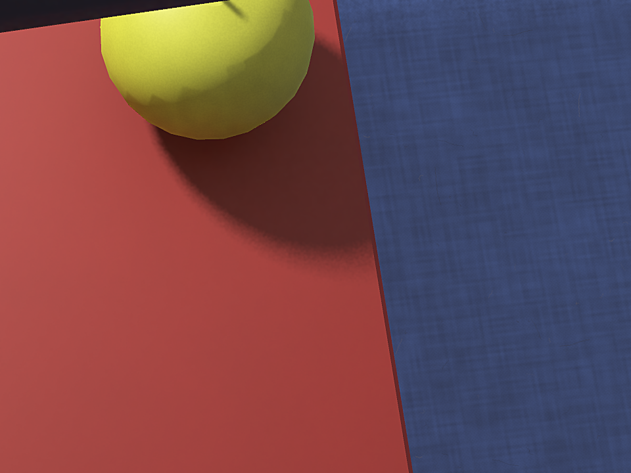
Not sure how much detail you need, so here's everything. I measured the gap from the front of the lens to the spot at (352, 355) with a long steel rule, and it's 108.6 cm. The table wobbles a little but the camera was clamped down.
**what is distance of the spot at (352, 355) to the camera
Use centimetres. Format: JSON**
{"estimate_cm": 108.6}

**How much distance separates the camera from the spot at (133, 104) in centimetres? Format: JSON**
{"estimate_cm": 107.4}

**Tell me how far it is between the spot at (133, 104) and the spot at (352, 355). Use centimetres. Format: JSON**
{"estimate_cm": 13}

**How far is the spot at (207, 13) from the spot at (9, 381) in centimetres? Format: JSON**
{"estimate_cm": 16.2}

